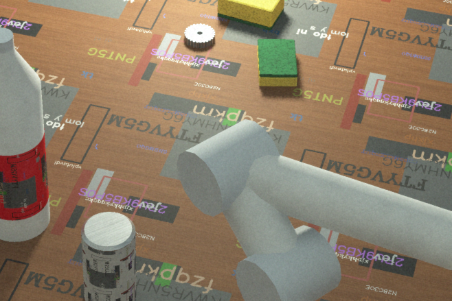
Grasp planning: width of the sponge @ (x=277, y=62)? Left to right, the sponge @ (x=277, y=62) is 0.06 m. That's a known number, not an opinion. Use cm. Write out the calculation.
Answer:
Physical size ≈ 6.0 cm (from the question)
Answer: 6.0 cm
